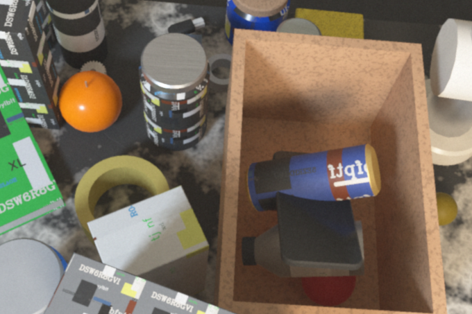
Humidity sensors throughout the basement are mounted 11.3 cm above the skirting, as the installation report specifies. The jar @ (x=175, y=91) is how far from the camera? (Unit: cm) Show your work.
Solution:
Real size ≈ 7.2 cm
Endpoints: (141, 91), (208, 91)
Size in pixels = 208 − 141 = 67 px
Focal length ≈ 650 px
Depth = focal length × real size / size in pixels = 650 × 7.2 / 67 = 69.9 cm
